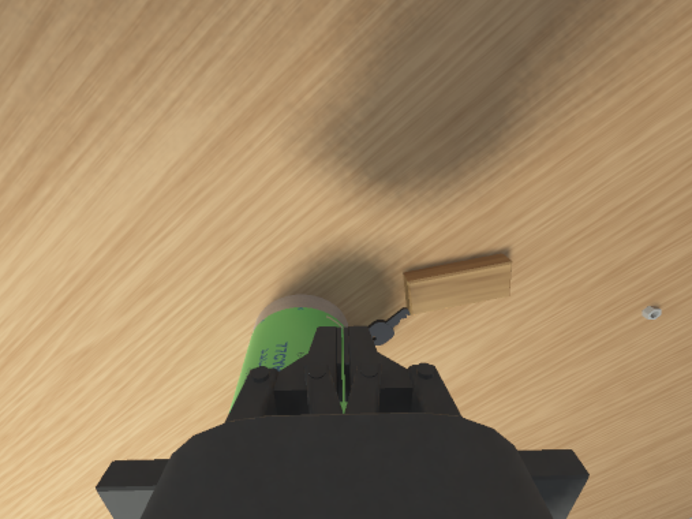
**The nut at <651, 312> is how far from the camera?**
233mm

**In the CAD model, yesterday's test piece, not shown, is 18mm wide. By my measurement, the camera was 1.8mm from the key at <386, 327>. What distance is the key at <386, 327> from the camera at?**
1.8mm can't be right. It looks like about 222mm.

